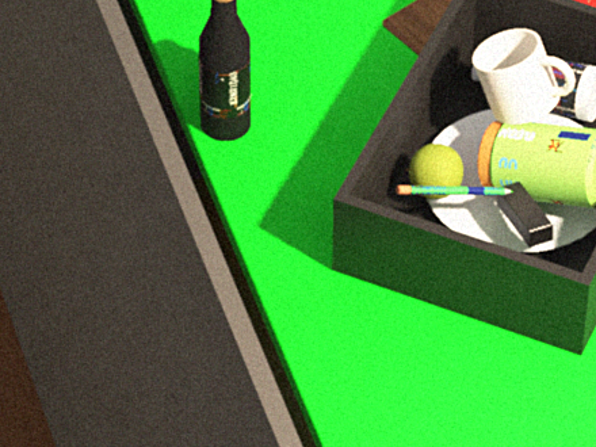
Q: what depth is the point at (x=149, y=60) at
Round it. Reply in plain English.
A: 15 ft from the camera.
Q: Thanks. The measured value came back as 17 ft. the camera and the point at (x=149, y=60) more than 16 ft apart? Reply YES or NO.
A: YES.
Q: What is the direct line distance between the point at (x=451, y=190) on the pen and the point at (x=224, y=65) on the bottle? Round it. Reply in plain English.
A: Straight line: 1 ft.
